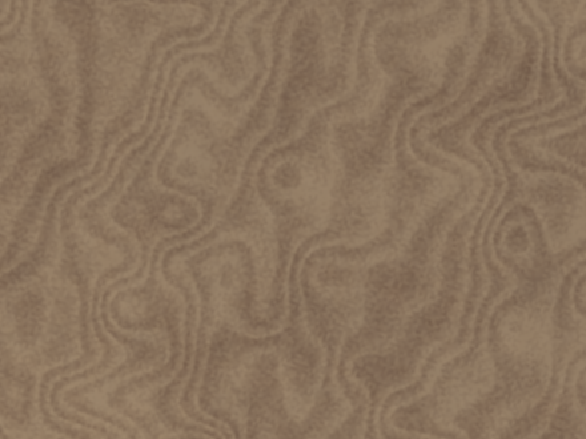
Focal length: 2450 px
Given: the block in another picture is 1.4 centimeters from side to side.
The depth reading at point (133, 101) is 69.8 centimeters.
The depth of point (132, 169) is 70.2 centimeters.
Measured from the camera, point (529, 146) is 71.5 centimeters away.
